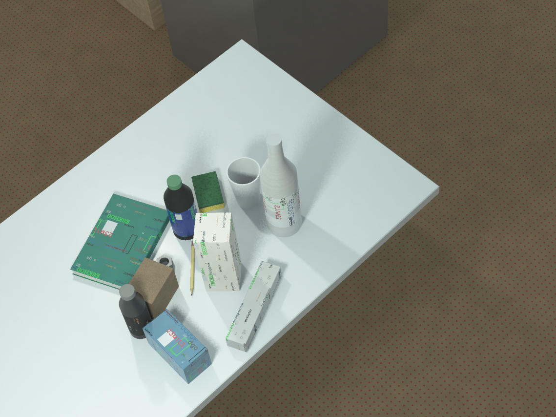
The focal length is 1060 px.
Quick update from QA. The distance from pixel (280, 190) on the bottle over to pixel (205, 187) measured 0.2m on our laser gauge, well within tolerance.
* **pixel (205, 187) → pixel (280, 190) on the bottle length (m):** 0.2
